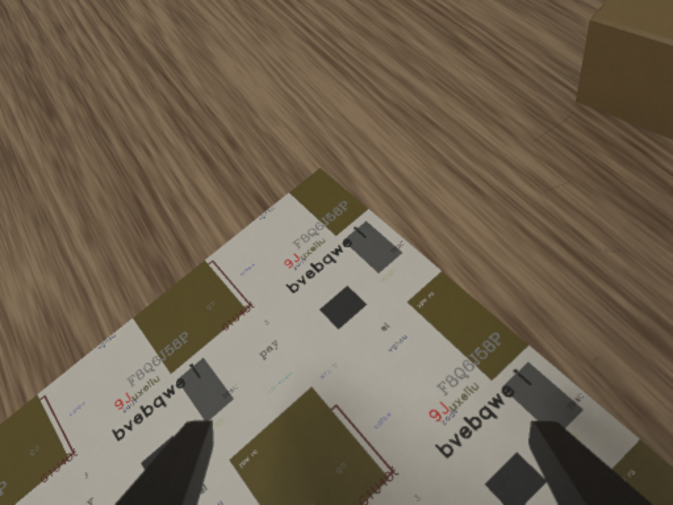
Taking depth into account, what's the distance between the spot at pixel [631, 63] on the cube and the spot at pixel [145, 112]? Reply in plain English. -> Close to 7 inches.
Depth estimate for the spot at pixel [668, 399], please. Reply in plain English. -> I'd say 6 inches.
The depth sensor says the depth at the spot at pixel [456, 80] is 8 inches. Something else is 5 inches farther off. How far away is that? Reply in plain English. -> That would be 13 inches.
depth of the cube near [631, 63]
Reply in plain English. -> The camera is 6 inches from the cube near [631, 63].
